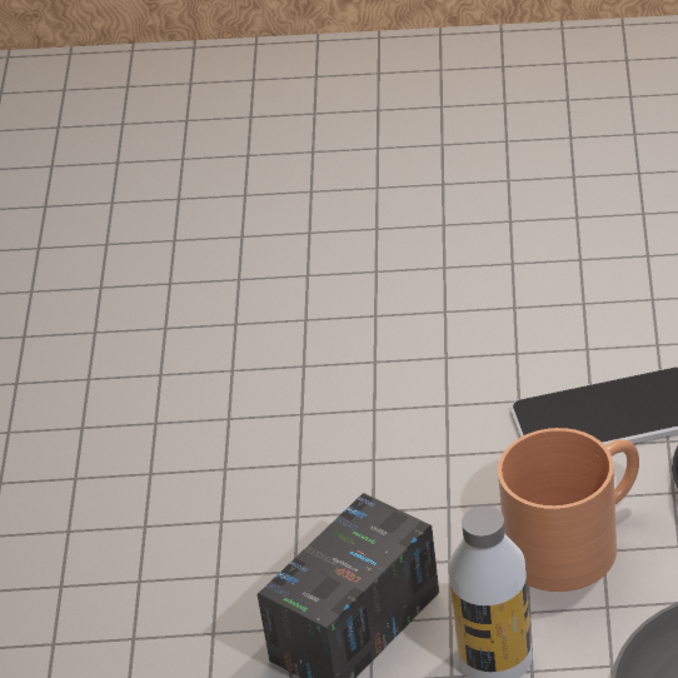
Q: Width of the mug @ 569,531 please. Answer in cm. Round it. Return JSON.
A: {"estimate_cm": 9}
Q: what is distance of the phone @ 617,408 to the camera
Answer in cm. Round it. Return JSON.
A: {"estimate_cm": 210}
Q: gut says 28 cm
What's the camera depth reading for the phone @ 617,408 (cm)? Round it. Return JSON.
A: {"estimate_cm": 210}
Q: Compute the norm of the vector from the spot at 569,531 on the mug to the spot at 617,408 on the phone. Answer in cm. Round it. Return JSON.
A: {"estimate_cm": 21}
